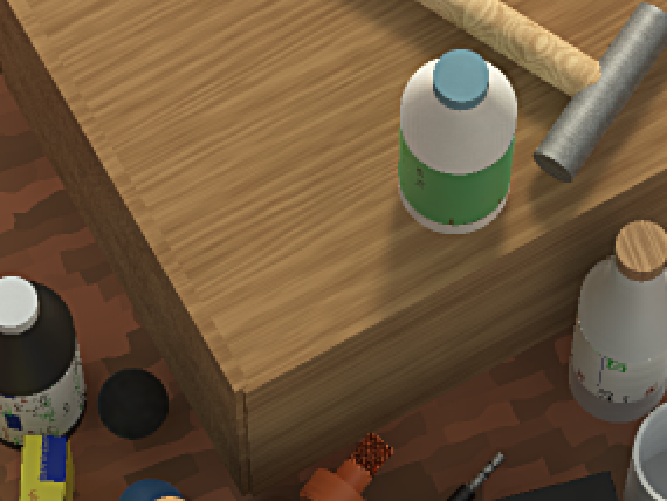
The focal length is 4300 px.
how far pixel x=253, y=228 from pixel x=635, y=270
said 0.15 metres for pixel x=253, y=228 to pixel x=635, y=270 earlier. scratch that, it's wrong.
0.22 metres
